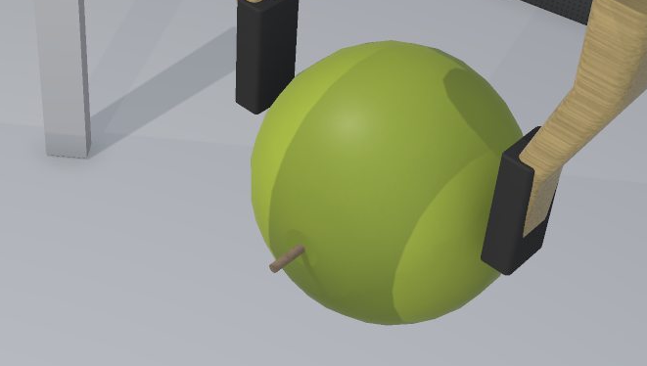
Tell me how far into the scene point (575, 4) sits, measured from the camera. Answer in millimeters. roughly 2322 millimeters
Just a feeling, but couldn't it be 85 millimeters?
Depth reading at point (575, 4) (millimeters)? roughly 2322 millimeters
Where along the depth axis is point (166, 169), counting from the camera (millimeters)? roughly 1915 millimeters
